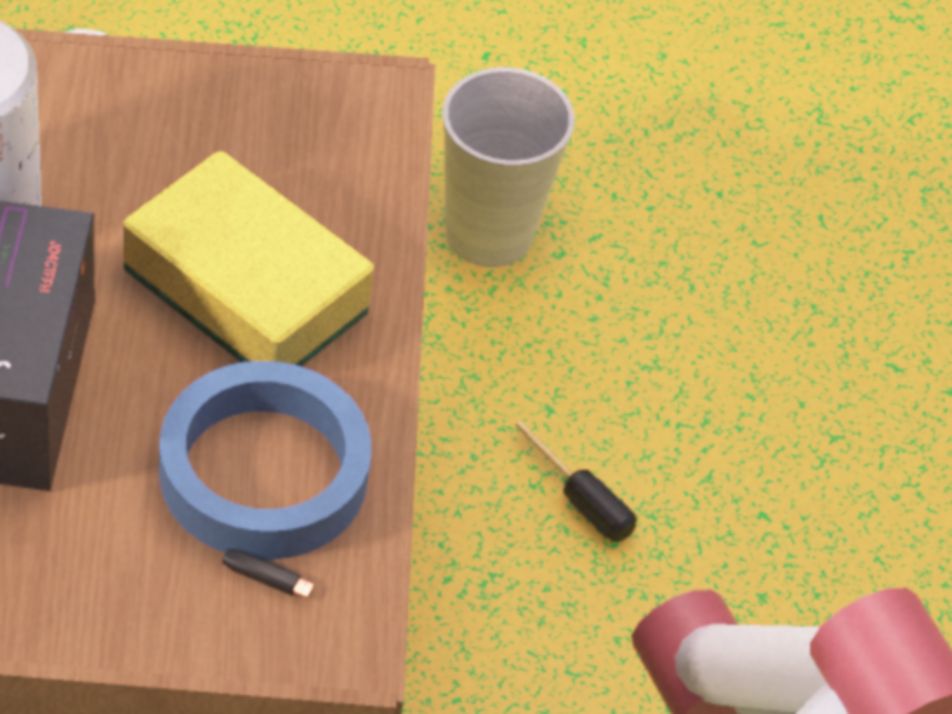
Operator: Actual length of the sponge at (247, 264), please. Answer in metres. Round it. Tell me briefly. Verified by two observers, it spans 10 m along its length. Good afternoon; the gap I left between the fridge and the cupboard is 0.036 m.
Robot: 10 m can't be right. It looks like about 0.1 m.
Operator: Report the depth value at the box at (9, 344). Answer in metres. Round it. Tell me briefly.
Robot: 1.3 m from the camera.
